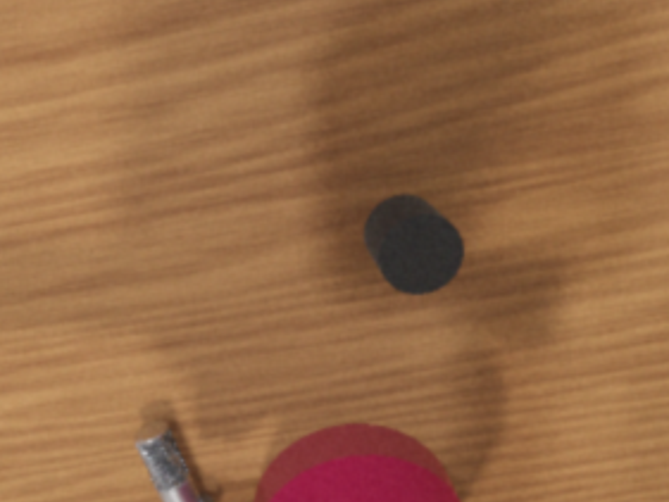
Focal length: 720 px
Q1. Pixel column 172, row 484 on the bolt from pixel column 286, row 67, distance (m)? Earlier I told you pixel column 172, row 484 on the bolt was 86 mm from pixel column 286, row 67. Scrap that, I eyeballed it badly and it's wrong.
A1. 0.105

